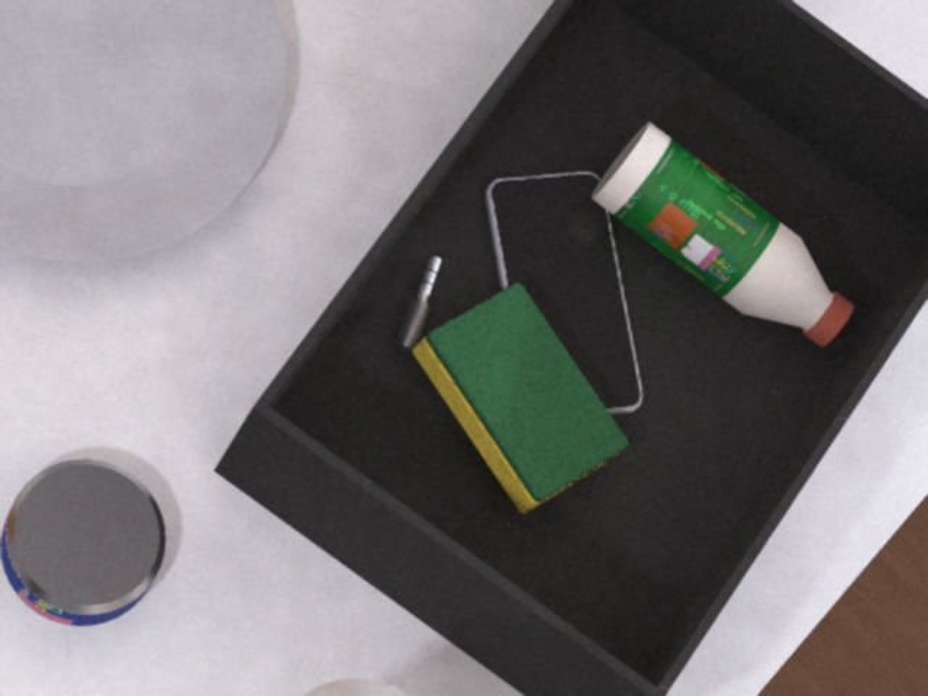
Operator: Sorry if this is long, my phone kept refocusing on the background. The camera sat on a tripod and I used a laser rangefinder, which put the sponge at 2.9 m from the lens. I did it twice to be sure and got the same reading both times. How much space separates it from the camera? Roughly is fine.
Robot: It's 2.9 m.
